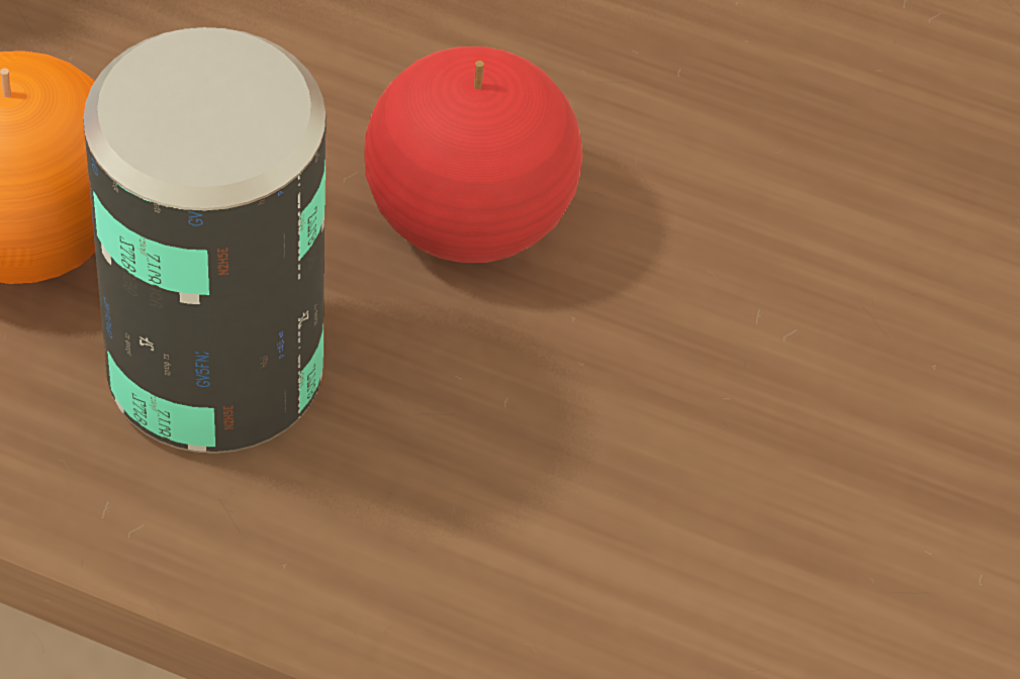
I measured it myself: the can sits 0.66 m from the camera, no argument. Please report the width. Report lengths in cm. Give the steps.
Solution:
Depth = 66.0 cm, as given
Opposite edges: (95, 250), (324, 230)
Size in pixels = √((324 - 95)² + (250 - 230)²) = 230 px
Focal length ≈ 2820 px
Physical size = depth × size in pixels / focal length = 66.0 × 230 / 2820 = 5.4 cm
